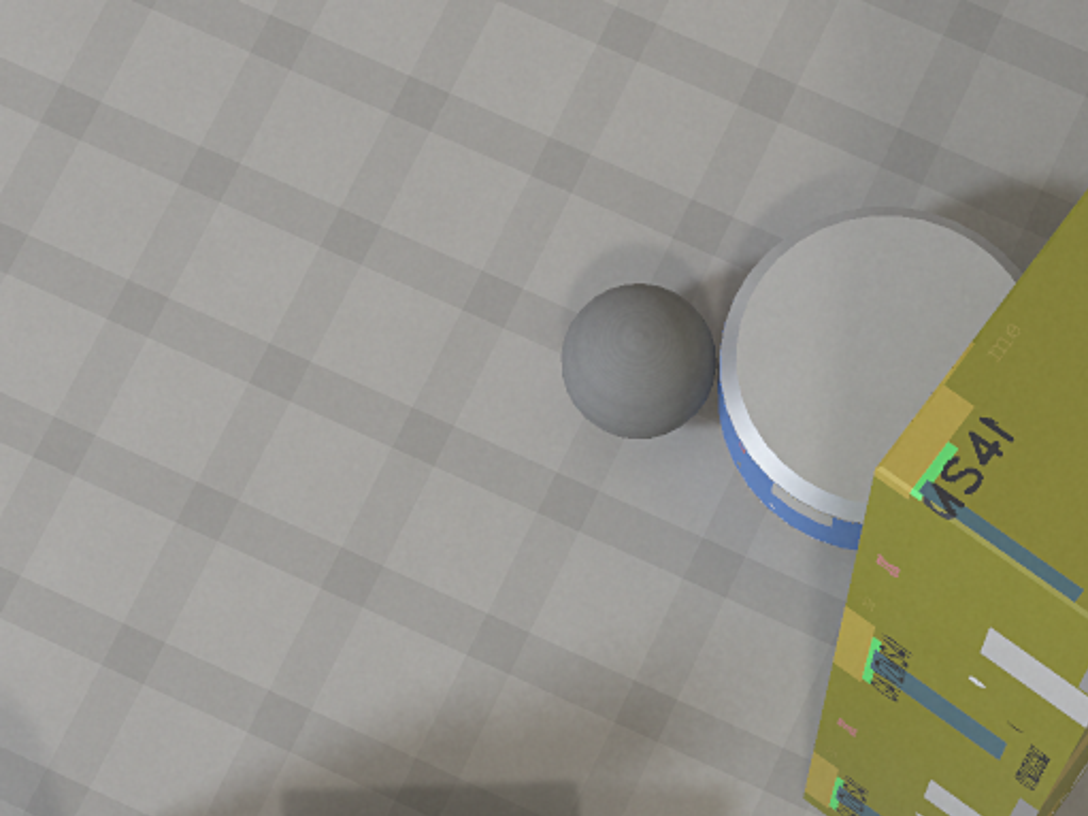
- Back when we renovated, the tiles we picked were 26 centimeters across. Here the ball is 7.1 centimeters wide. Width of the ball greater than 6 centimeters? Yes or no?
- yes
